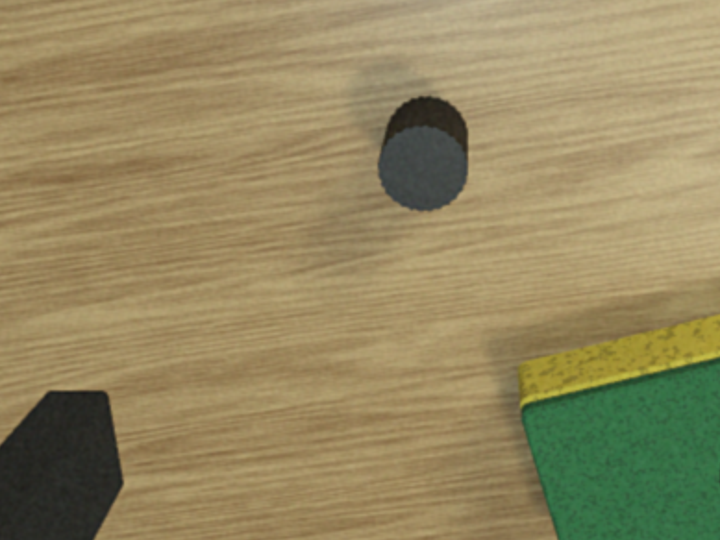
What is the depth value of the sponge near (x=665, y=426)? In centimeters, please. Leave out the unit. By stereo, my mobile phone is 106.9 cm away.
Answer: 29.6
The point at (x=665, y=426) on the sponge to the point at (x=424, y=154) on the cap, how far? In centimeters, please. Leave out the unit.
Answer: 11.1
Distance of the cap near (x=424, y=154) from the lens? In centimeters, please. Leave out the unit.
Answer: 26.8
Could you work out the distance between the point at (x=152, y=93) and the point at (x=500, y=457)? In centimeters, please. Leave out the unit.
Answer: 16.4
